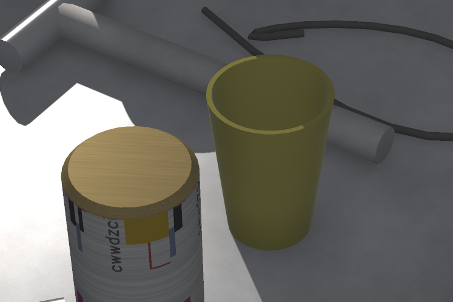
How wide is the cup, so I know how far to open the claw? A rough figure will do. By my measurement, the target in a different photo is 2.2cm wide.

Approximately 6cm.

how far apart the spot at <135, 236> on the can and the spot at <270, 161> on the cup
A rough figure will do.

Roughly 11cm.

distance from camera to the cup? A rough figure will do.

About 84cm from the camera.

